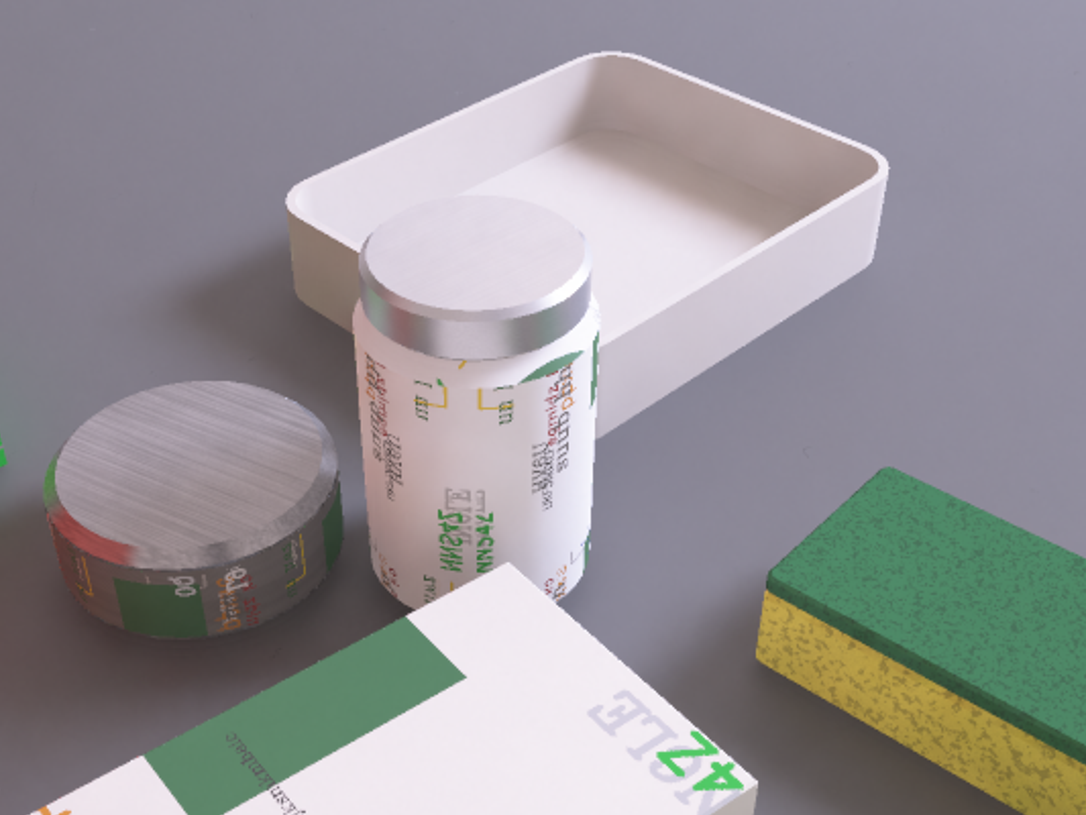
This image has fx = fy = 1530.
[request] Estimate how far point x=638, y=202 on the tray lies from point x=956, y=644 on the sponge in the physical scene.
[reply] Around 28.2 cm.
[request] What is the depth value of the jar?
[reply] Around 38 cm.
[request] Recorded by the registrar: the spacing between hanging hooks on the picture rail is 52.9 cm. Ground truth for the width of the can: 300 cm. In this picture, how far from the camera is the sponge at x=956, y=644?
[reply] Around 38.4 cm.
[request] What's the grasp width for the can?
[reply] It looks closer to 8.1 cm, so I'd double-check that 300 cm.
